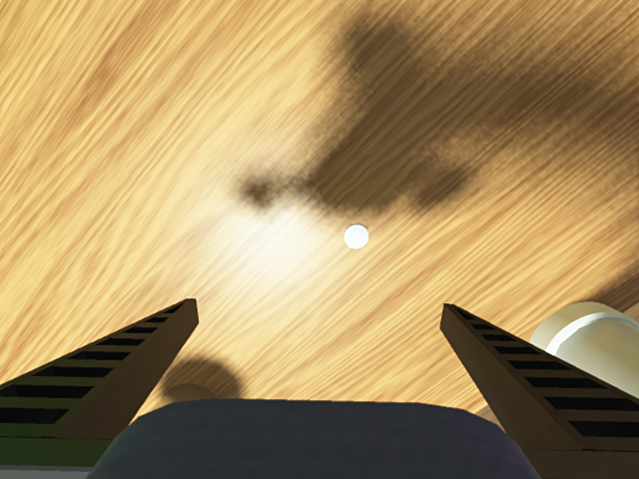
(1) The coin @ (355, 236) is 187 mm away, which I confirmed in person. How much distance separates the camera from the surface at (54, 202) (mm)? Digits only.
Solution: 178
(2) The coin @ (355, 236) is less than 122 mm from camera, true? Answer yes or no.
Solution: no
